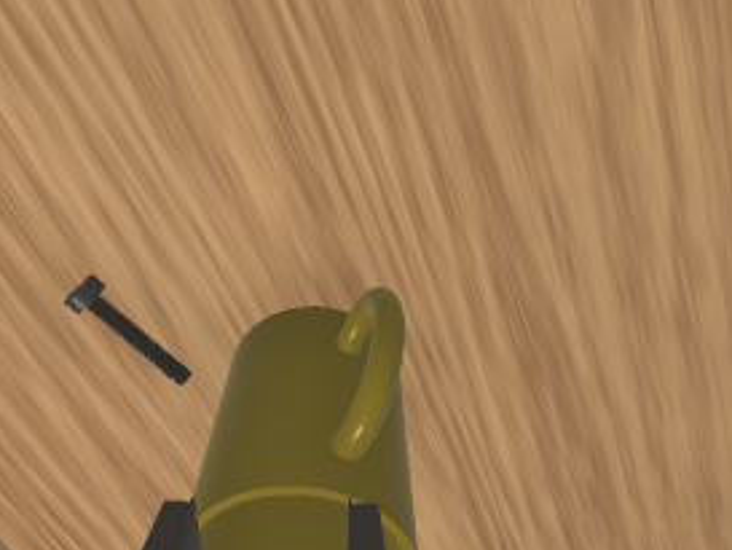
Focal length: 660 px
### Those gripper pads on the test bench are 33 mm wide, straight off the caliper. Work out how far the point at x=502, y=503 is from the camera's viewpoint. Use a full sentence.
The range from the camera to the point at x=502, y=503 is 311 mm.

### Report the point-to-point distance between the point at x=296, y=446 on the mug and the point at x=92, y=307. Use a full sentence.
Between the point at x=296, y=446 on the mug and the point at x=92, y=307, the distance is 110 mm.

